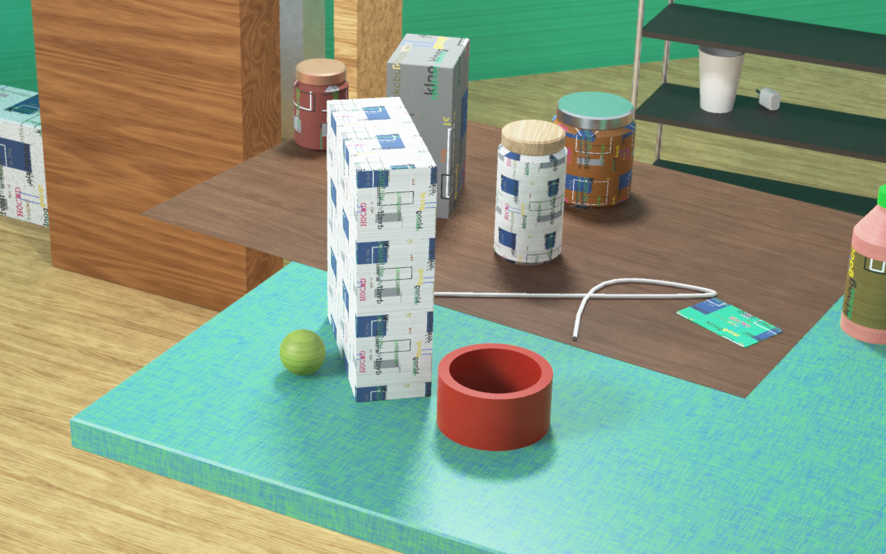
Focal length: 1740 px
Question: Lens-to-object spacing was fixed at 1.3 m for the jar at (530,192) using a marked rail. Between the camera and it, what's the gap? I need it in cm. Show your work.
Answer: Distance = 130.0 cm (given)
There's nothing to calculate: the depth is 130.0 cm.
